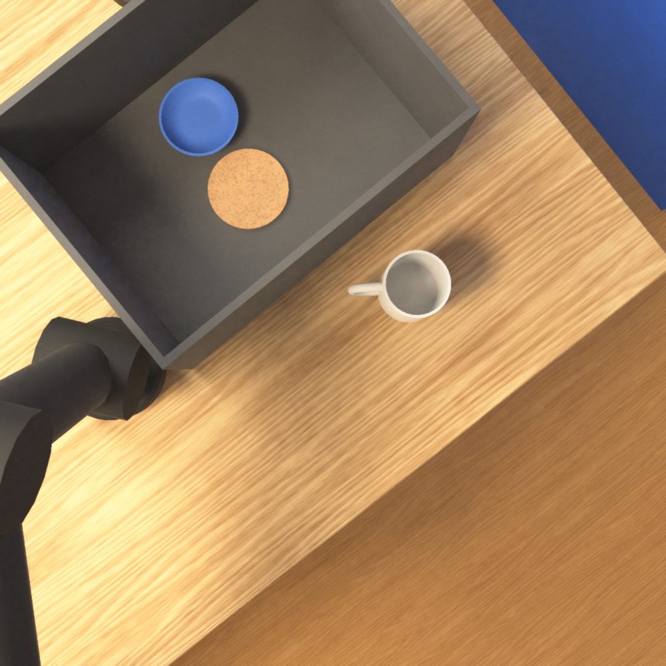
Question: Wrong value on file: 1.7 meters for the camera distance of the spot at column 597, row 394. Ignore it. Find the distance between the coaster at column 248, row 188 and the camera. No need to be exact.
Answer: 0.93 meters.

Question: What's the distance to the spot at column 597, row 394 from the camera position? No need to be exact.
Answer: 1.59 meters.

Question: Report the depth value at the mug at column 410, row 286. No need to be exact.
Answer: 0.93 meters.

